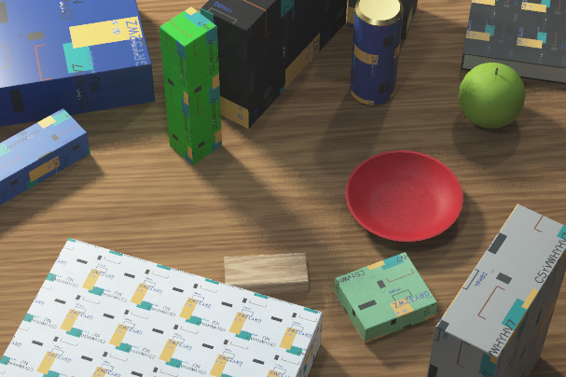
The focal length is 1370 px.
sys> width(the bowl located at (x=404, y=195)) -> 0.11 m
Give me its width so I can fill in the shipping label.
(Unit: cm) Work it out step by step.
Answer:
Actual span ≈ 11.0 cm (given)
Answer: 11.0 cm
